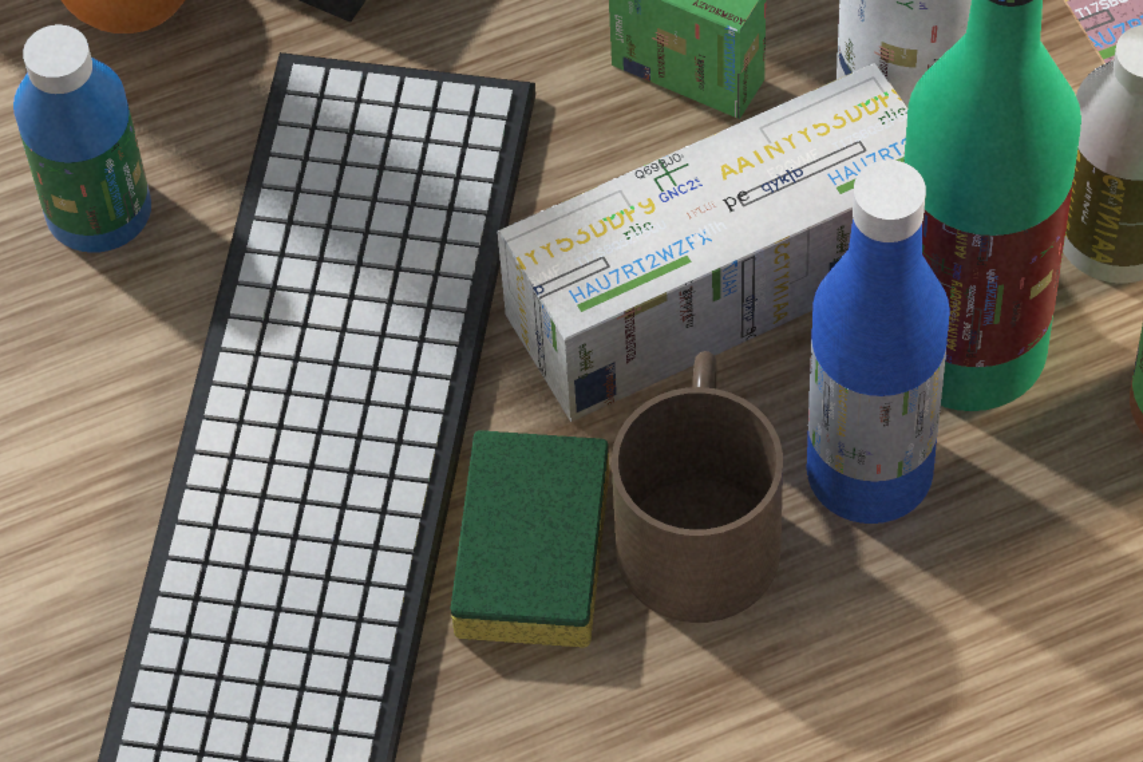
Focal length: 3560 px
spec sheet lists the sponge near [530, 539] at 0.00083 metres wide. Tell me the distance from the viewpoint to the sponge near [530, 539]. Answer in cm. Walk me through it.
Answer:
0.00083 metres can't be right, so I'll go by the picture.
Physical span ~ 6.5 cm
Edges: (460, 530), (600, 546)
Apparent span = sqrt((600 - 460)**2 + (546 - 530)**2) = 141 px
Depth = focal length * physical span / apparent span = 3560 * 6.5 / 141 = 164.1 cm
